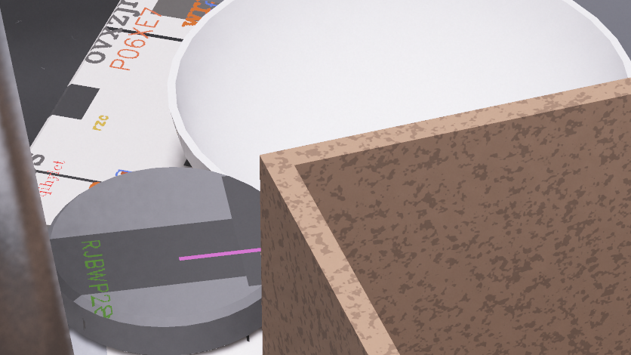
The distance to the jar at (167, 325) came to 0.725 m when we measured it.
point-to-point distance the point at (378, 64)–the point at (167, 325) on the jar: 0.307 m.
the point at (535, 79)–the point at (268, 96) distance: 0.105 m.
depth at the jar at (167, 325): 0.725 m.
